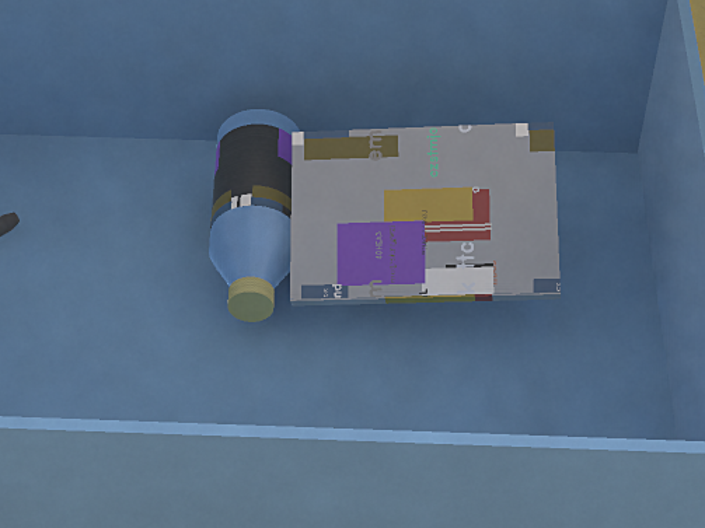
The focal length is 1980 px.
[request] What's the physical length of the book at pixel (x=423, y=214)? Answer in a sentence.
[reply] The overall length of the book at pixel (x=423, y=214) works out to 0.17 metres.
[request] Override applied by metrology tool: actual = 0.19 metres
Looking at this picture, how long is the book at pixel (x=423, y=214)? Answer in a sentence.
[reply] The longest visible dimension of the book at pixel (x=423, y=214) is 0.19 metres.
